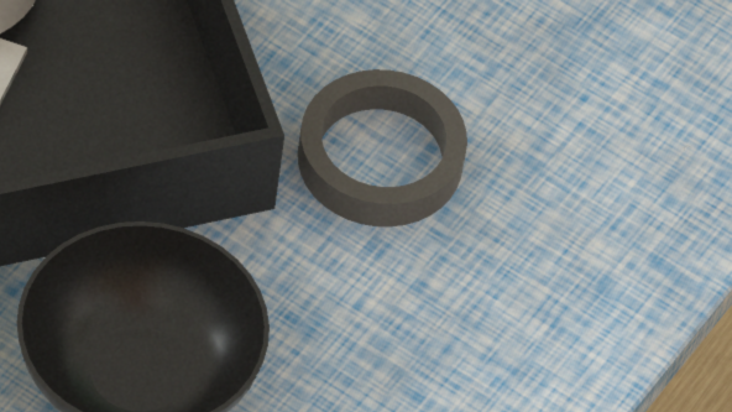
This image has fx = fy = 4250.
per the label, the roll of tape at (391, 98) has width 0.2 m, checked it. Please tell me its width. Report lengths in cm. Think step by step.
Actual span ~ 20.0 cm (your figure)
So the width is 20.0 cm.
